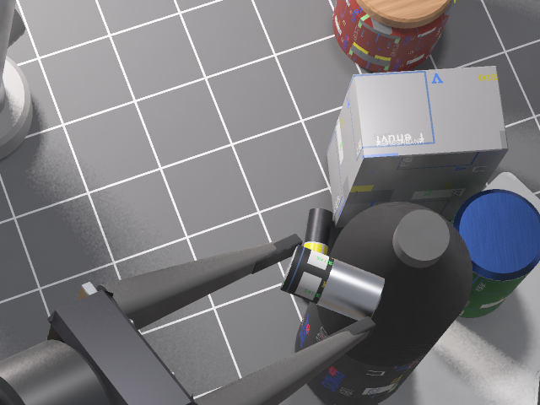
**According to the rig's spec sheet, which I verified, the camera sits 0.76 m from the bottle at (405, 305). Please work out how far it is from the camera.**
0.76 m

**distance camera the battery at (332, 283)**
0.677 m

